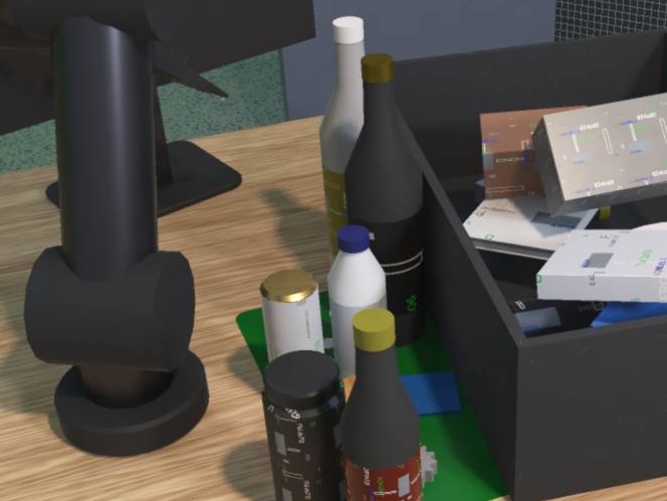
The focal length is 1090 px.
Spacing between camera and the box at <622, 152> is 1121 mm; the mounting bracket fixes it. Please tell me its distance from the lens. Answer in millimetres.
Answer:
The box at <622, 152> sits 1121 mm from the camera.
